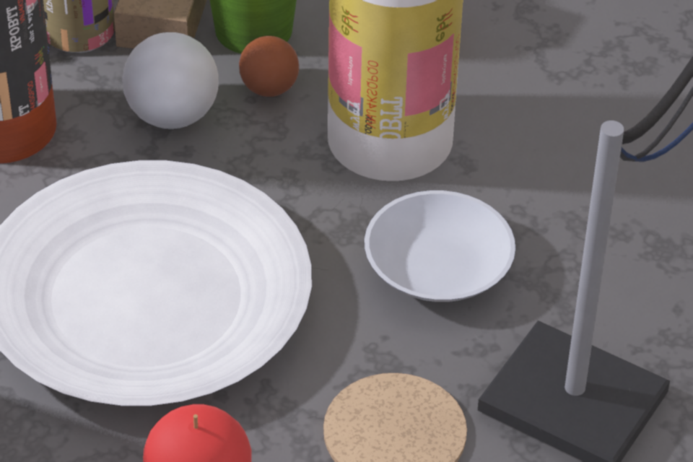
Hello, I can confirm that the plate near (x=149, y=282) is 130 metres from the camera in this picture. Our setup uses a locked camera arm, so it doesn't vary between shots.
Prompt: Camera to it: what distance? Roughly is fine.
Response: That 130 metres doesn't fit this picture. I'd estimate 1.4 metres.

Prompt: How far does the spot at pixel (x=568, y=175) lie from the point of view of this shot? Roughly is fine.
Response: Around 1.5 metres.

